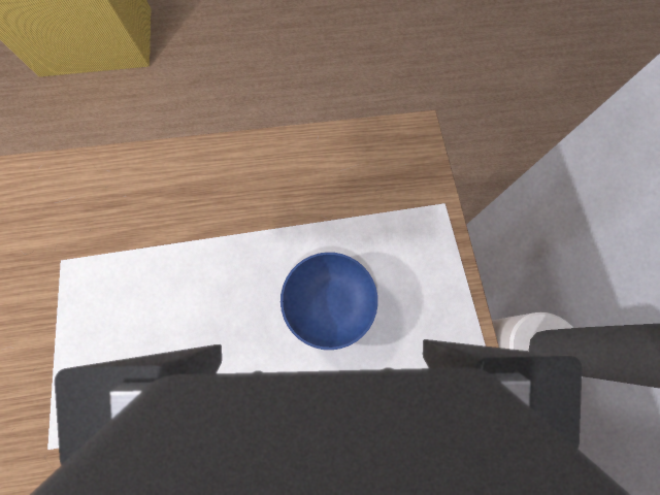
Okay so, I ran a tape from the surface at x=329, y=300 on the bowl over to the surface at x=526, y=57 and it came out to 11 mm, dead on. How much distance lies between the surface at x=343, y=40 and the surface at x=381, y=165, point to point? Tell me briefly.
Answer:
That's roughly 1365 mm.
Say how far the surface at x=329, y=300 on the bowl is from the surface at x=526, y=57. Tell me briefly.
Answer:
That 11 mm doesn't fit this picture. I'd estimate 1720 mm.
